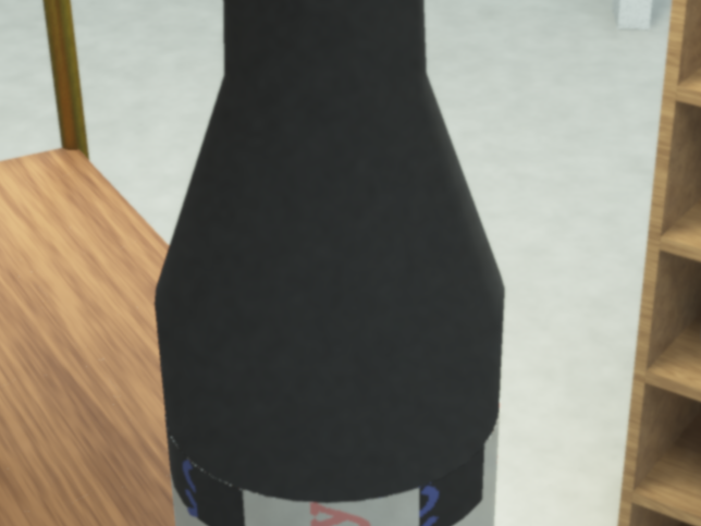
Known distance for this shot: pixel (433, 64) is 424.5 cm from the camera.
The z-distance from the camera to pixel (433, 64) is 424.5 cm.
